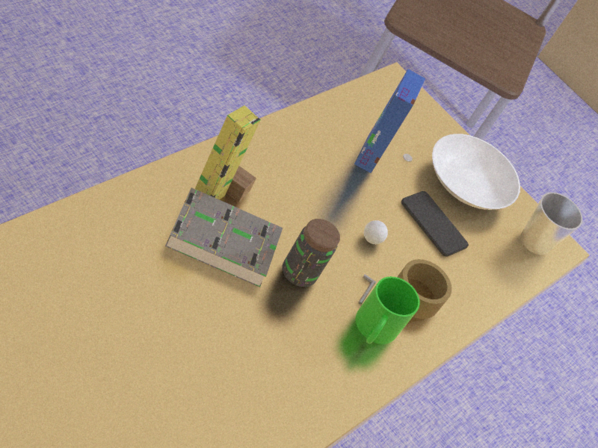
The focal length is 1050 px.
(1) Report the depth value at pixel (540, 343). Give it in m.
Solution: 3.02
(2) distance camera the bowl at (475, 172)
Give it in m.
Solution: 2.1
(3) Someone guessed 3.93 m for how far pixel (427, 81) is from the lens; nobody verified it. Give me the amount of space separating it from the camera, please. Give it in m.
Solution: 3.6
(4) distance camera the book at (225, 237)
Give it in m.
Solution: 1.73
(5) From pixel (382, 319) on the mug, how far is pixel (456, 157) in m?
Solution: 0.54
